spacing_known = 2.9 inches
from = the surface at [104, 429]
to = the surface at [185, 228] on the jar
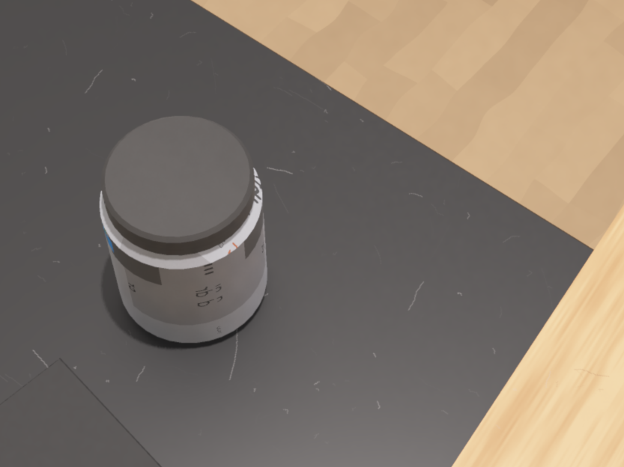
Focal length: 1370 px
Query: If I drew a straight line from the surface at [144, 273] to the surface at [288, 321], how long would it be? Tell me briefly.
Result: 2.8 inches
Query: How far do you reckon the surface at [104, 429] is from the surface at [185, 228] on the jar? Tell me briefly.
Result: I get 2.9 inches.
